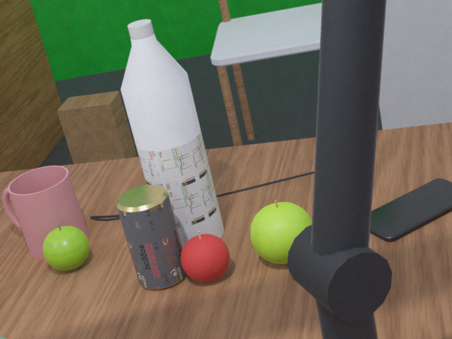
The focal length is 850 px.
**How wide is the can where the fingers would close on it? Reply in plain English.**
64 millimeters

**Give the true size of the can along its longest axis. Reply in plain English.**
Estimated 133 millimeters.

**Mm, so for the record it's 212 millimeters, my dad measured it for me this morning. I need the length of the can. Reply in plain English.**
Based on your figure, 212 millimeters.

